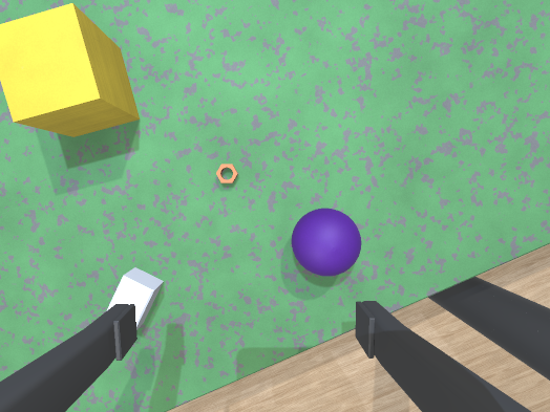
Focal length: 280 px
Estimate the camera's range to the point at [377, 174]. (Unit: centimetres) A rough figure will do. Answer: 20
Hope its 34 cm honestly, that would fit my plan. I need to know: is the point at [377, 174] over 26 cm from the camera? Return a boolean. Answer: False
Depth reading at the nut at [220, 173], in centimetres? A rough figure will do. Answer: 19
